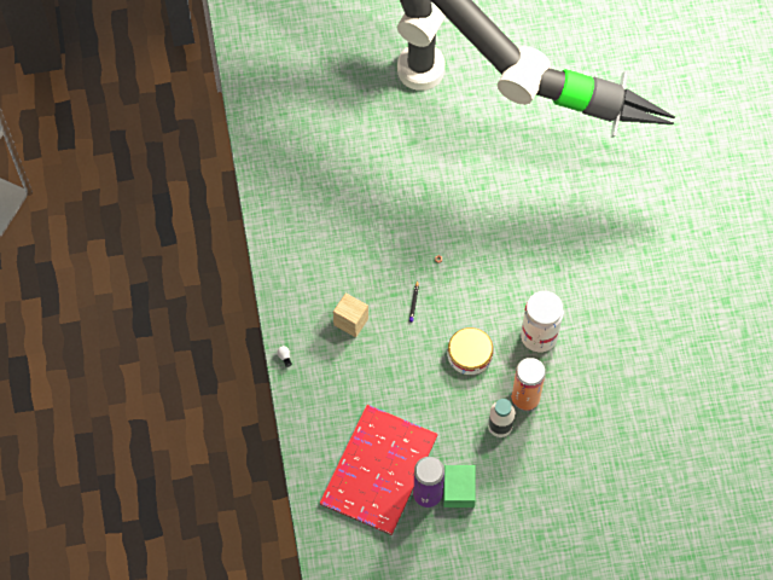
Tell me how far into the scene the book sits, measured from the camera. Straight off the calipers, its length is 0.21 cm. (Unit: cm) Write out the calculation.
0.21 cm can't be right, so I'll go by the picture.
Real span ≈ 20.9 cm
Edges: (355, 519), (402, 418)
Span in pixels = √((402 - 355)² + (519 - 418)²) = 111 px
Focal length ≈ 1810 px
Depth = focal length · real span / span in pixels = 1810 · 20.9 / 111 = 340.8 cm
